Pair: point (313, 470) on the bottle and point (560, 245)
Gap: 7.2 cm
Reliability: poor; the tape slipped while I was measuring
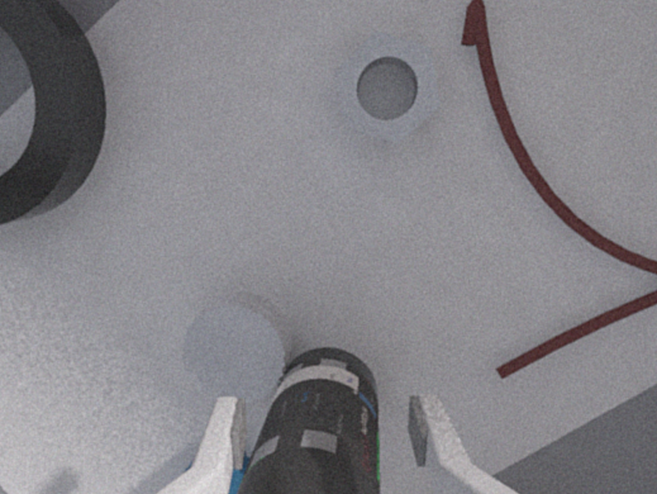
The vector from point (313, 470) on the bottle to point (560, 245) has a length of 15 cm.
